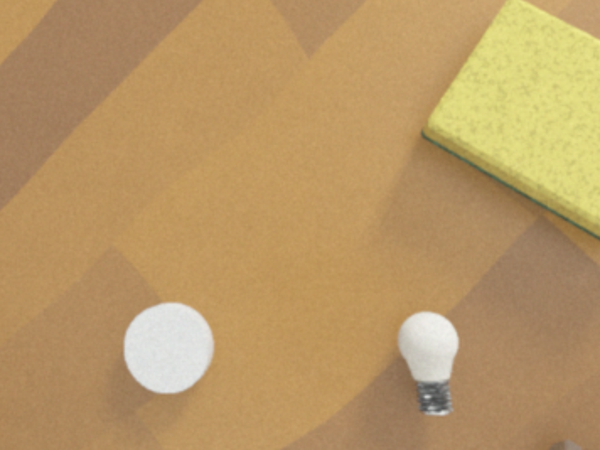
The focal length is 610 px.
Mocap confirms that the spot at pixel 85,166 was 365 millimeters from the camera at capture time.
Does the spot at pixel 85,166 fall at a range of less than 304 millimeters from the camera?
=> No
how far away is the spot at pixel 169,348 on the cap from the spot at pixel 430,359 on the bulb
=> 142 millimeters
